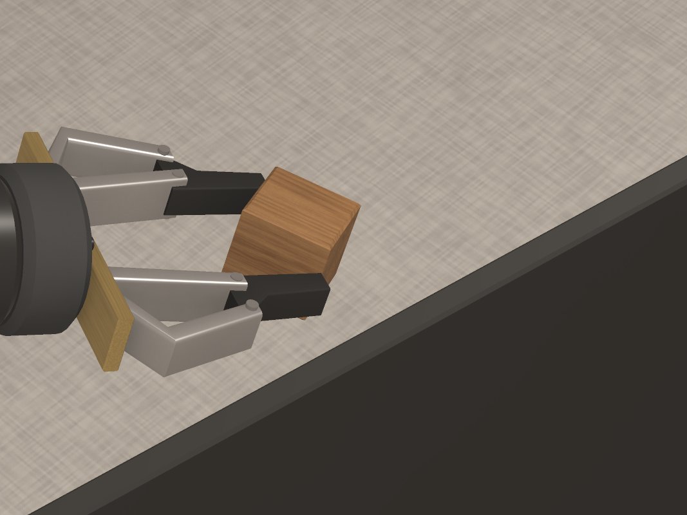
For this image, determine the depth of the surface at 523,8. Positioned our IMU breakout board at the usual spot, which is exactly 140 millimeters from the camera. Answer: 1453 millimeters, roughly.
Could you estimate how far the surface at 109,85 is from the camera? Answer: Depth: 1406 millimeters.
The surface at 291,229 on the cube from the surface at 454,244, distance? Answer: Looks like 391 millimeters.
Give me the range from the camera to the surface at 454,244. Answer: About 1340 millimeters.
